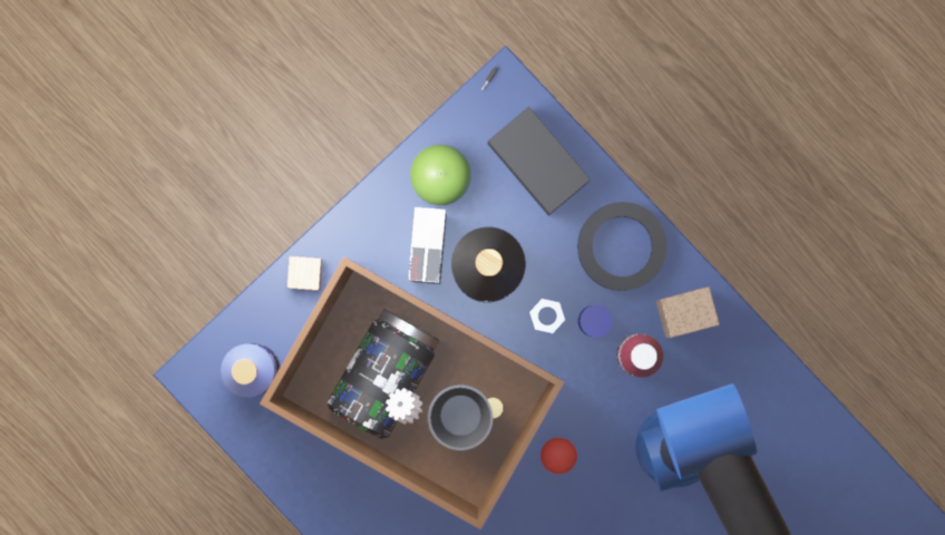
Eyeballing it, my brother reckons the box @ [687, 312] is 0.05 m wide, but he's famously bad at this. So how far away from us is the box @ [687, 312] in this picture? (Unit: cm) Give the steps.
Actual size ≈ 6.6 cm
Opposite edges: (661, 319), (713, 305)
Apparent size = √((713 - 661)² + (319 - 305)²) = 54 px
Focal length ≈ 2590 px
Distance = focal length × actual size / apparent size = 2590 × 6.6 / 54 = 316.6 cm
